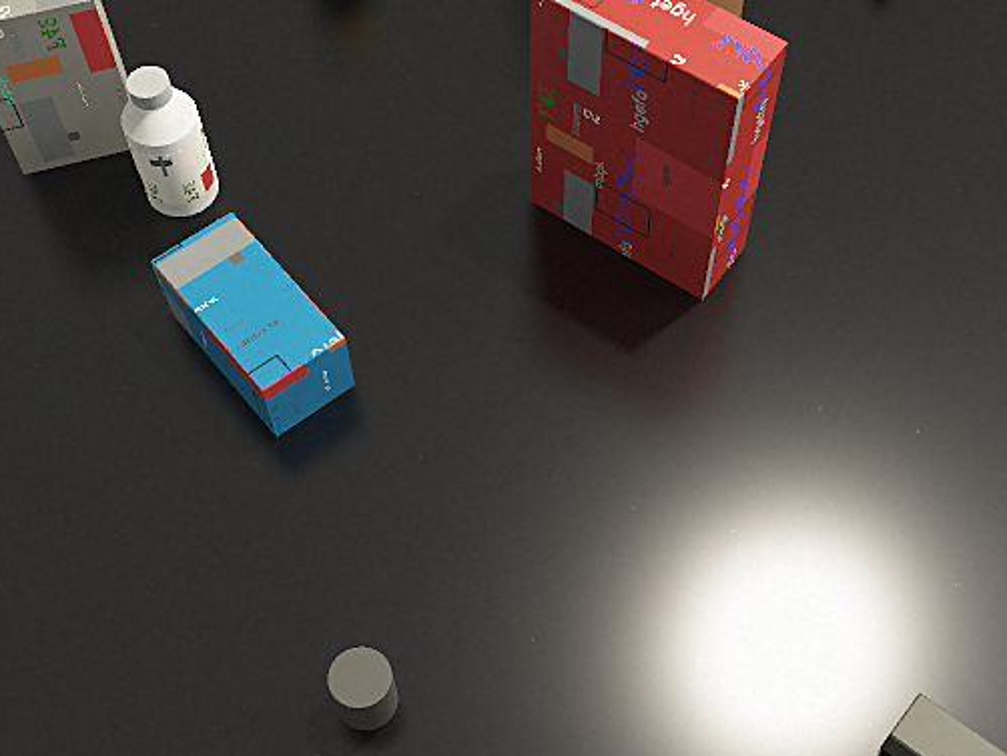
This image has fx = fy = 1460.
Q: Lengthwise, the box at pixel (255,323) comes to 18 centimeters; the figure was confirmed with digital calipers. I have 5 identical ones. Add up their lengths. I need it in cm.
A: 90 centimeters.
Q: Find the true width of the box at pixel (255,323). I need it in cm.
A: About 9.3 centimeters.
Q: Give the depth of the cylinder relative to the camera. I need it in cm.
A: About 107.8 centimeters.
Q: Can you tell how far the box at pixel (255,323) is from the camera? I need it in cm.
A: About 120 centimeters.
